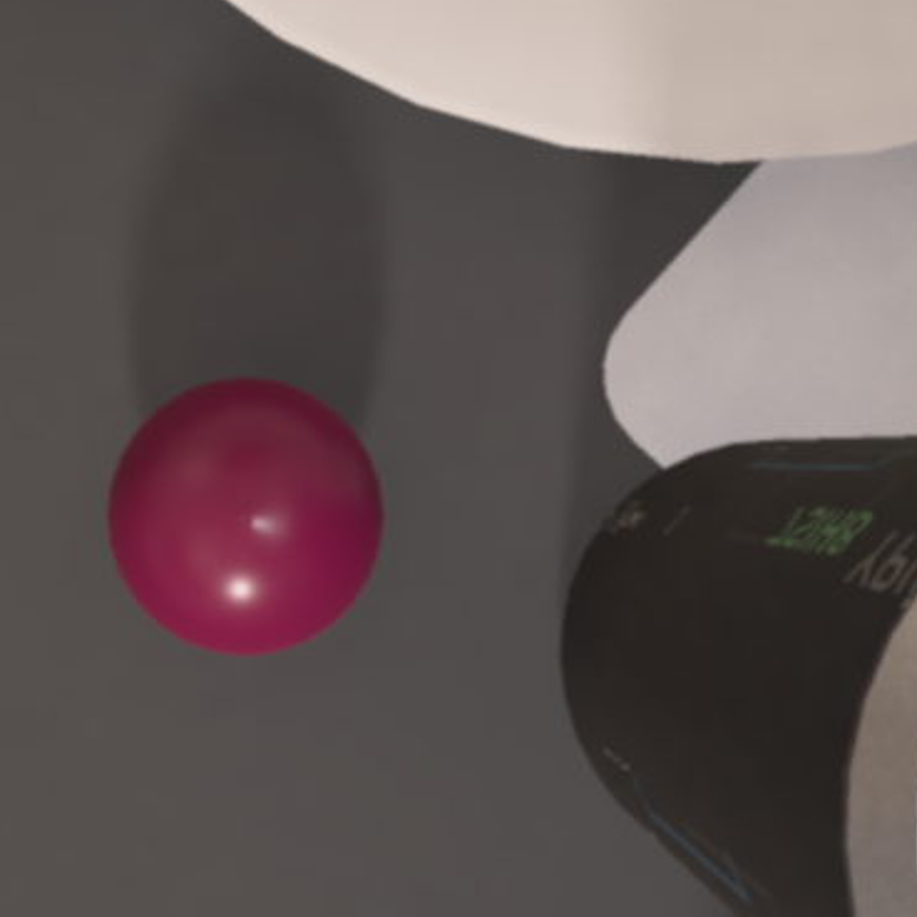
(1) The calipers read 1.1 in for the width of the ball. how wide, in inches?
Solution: 1.1
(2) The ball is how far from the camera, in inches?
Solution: 5.9
